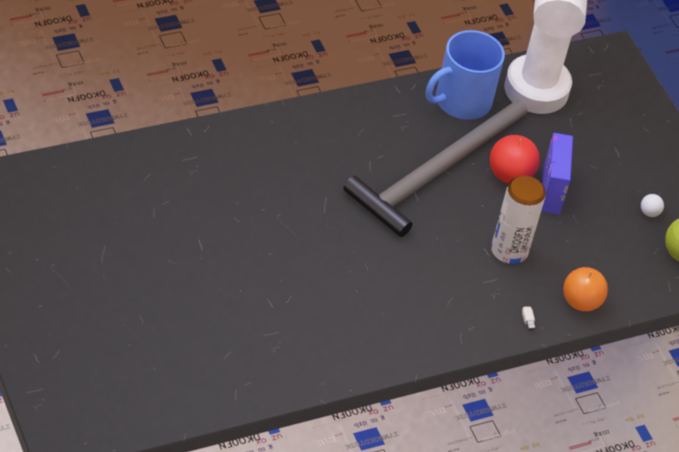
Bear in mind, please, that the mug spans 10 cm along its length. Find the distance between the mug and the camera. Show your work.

True size = 10.0 cm (as stated)
Opposite edges: (450, 114), (488, 34)
Size in pixels = sqrt((488 - 450)^2 + (114 - 34)^2) = 89 px
Focal length: about 2340 px
Depth = focal length * true size / size in pixels = 2340 * 10.0 / 89 = 262.9 cm
